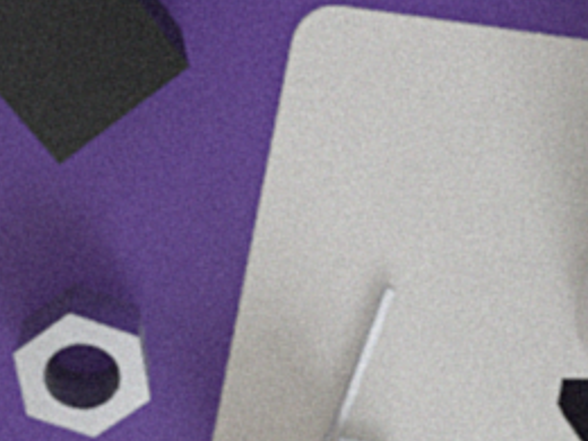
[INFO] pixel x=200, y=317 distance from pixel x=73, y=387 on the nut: 4 centimetres.
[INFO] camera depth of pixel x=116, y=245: 23 centimetres.
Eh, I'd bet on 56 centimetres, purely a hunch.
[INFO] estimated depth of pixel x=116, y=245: 23 centimetres.
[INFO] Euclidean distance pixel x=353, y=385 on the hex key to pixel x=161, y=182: 8 centimetres.
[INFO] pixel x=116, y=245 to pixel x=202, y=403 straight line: 5 centimetres.
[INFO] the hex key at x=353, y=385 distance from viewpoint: 25 centimetres.
